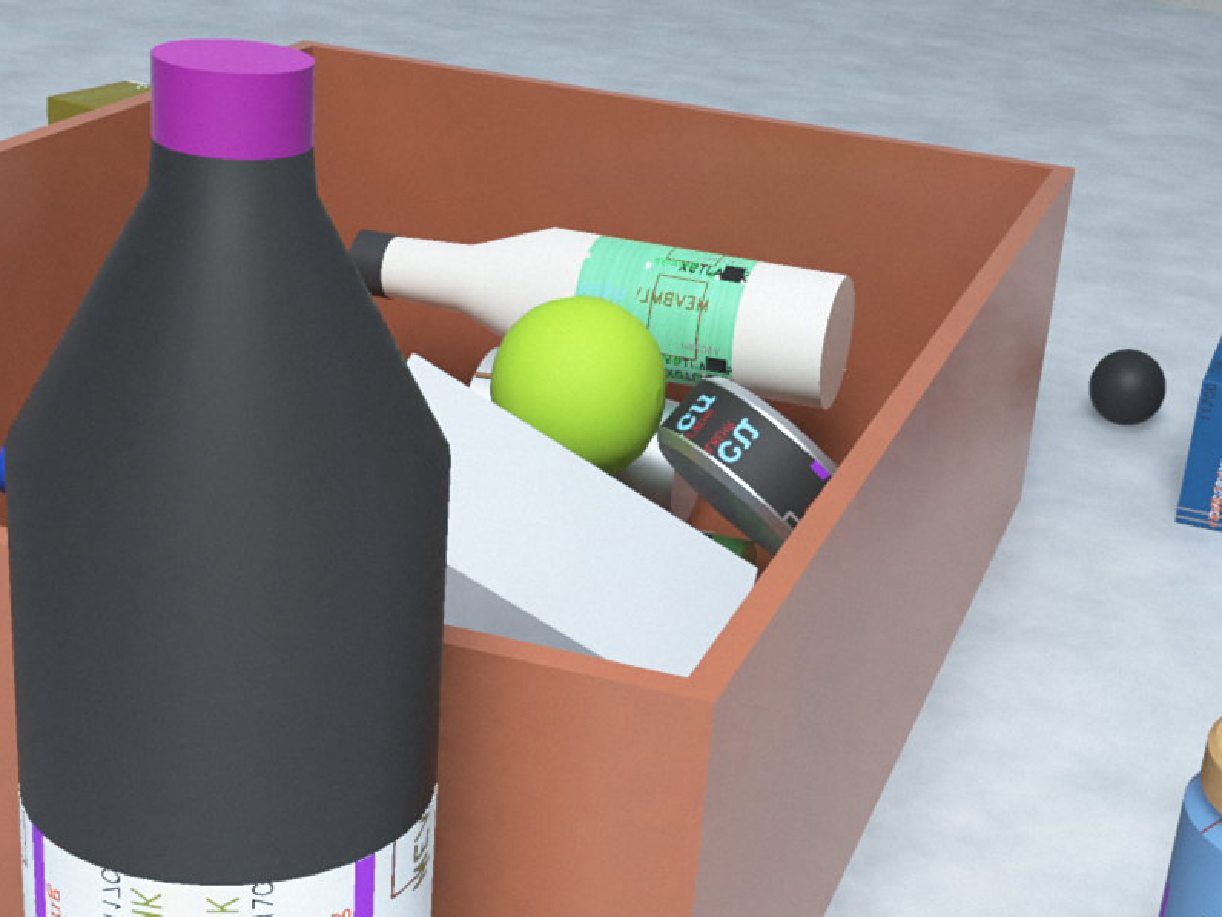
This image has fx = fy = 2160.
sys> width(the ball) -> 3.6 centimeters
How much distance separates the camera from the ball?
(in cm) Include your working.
Real size ≈ 3.6 cm (from the question)
Endpoints: (1089, 387), (1165, 387)
Size in the image = 1165 - 1089 = 76 px
Distance = focal length × real size / size in the image = 2160 × 3.6 / 76 = 102.3 cm
